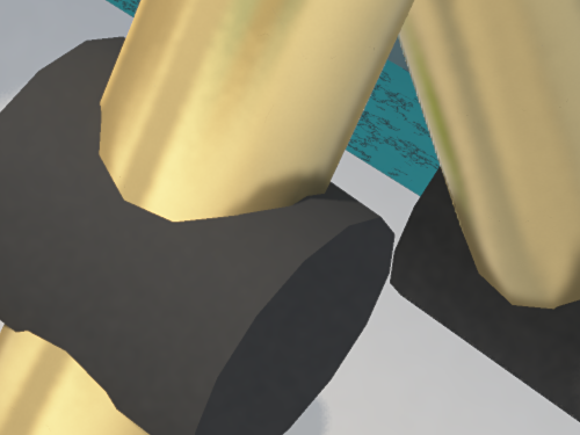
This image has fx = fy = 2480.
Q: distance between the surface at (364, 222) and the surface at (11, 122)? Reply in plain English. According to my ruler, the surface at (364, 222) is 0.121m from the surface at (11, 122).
It comes to 0.121m.
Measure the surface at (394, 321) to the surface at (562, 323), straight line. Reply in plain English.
It comes to 0.577m.
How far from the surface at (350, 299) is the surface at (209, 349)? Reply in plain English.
I get 0.078m.
